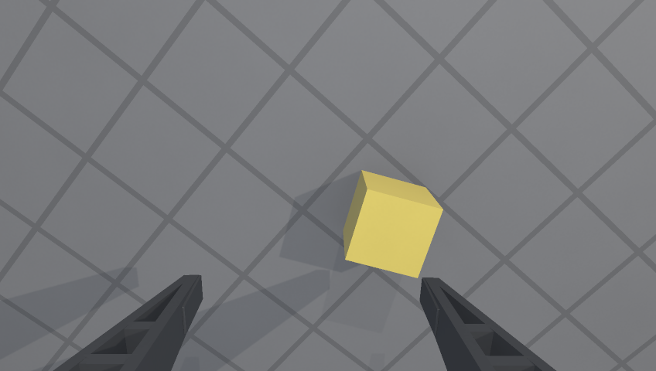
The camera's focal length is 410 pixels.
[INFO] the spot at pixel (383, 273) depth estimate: 159mm
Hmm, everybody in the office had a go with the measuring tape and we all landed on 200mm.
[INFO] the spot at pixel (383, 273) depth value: 200mm
